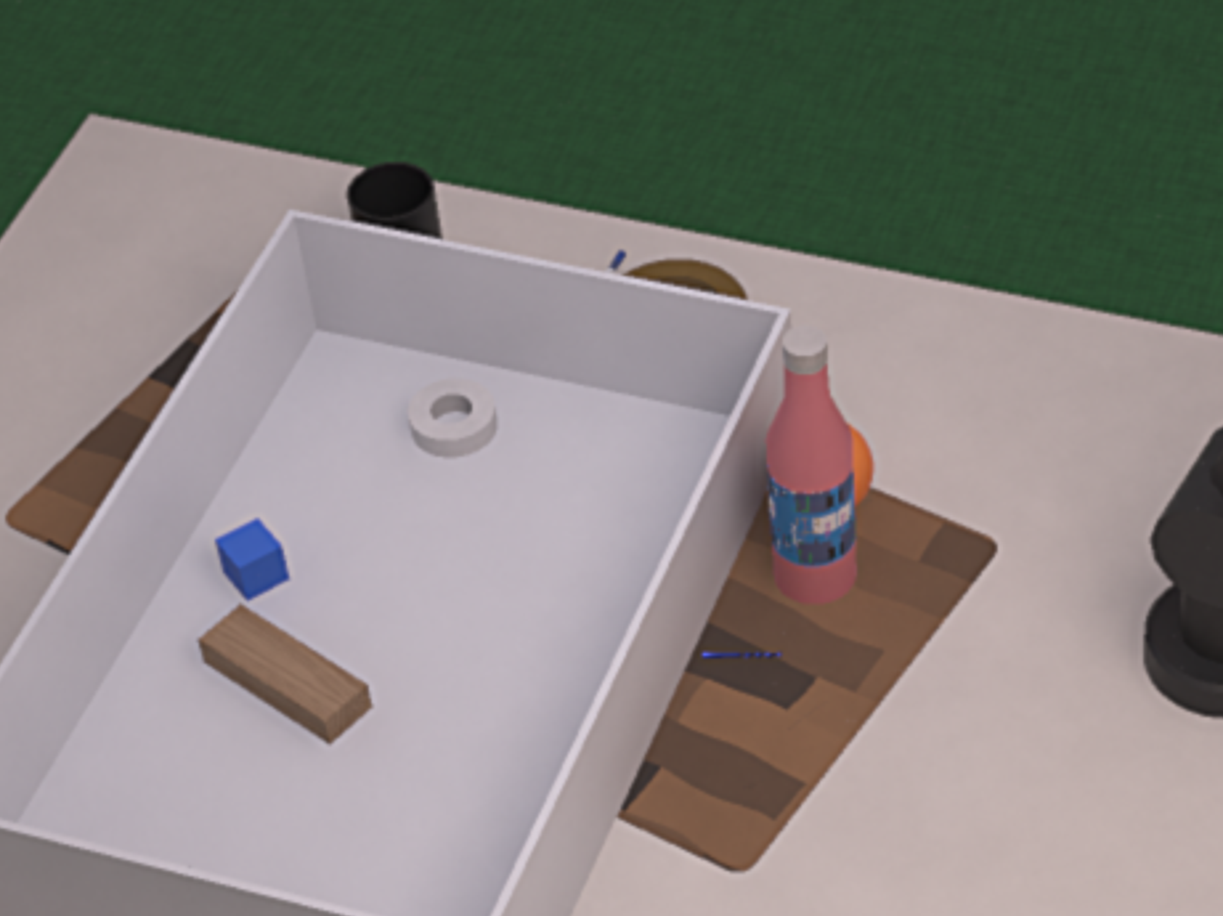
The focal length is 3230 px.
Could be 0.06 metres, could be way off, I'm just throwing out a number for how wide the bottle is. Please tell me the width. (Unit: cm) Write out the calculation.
Depth ≈ 223.3 cm
Edges: (767, 467), (852, 464)
Span in the image = √((852 − 767)² + (467 − 464)²) = 85 px
Real span = depth × span in the image ÷ focal length = 223.3 × 85 ÷ 3230 = 5.9 cm
